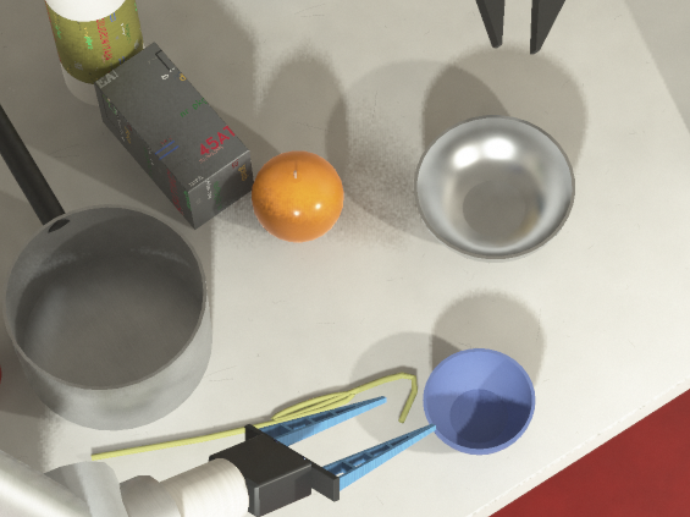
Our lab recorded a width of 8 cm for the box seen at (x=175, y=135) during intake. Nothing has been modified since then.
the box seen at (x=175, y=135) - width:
8 cm
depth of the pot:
238 cm
